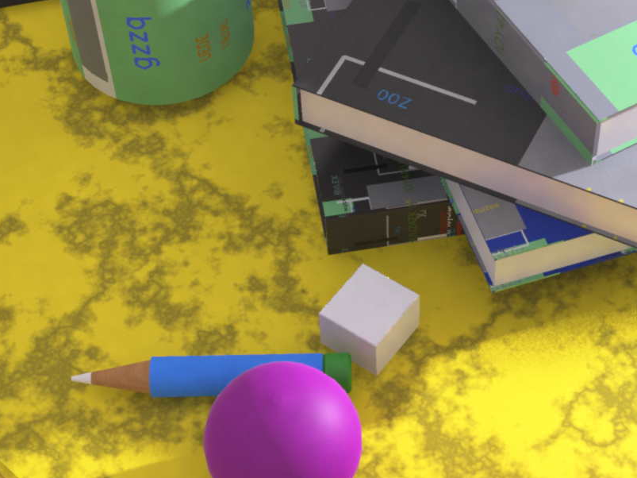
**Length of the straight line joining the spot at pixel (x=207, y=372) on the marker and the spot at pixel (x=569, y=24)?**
The direct distance between the spot at pixel (x=207, y=372) on the marker and the spot at pixel (x=569, y=24) works out to 19 cm.

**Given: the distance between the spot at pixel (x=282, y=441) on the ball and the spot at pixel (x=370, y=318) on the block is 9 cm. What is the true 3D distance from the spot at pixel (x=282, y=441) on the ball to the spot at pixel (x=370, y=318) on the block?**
Straight-line distance, the spot at pixel (x=282, y=441) on the ball to the spot at pixel (x=370, y=318) on the block: 9 cm.

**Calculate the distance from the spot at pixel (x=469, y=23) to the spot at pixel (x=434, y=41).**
The direct distance between the spot at pixel (x=469, y=23) and the spot at pixel (x=434, y=41) works out to 2 cm.

